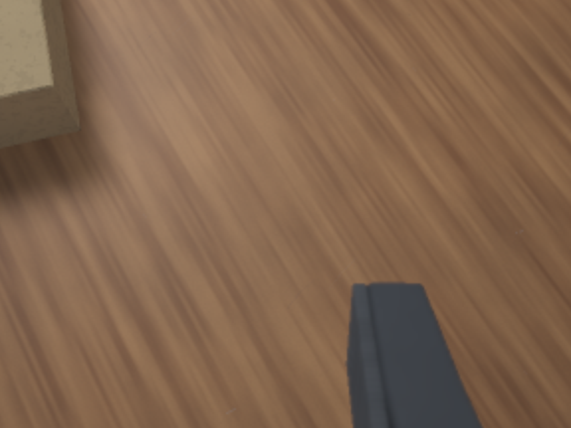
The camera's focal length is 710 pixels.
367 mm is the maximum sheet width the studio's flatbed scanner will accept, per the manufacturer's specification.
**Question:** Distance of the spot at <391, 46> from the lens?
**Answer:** approximately 356 mm

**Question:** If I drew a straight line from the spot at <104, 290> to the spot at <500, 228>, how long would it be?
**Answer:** approximately 180 mm

